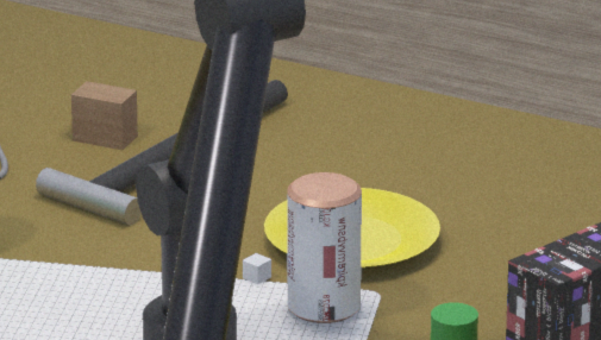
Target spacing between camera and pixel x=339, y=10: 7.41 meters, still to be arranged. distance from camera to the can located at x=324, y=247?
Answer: 2.95 meters
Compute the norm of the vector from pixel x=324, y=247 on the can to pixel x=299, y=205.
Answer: 0.04 meters
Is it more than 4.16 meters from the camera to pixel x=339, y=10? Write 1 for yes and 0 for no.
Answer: 1
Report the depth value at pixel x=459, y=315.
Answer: 2.89 meters
